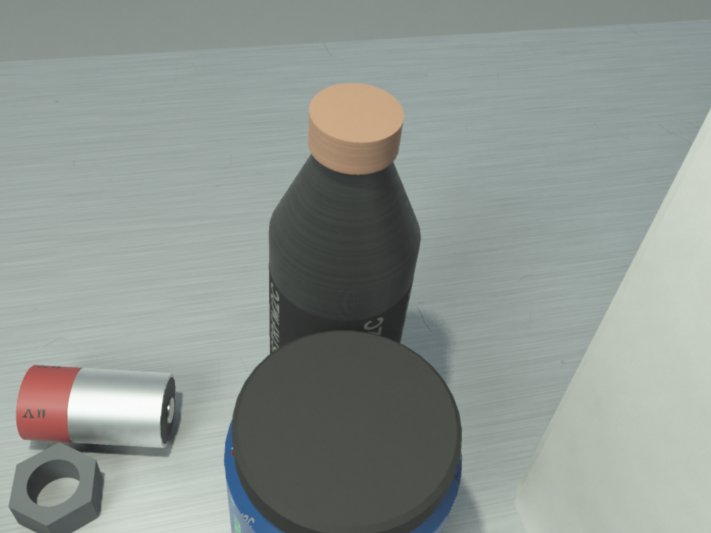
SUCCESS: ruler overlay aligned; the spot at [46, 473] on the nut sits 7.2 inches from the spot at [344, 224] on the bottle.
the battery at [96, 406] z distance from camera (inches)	13.2
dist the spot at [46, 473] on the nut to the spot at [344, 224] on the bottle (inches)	7.2
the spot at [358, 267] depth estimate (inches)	10.4
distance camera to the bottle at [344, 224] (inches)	10.1
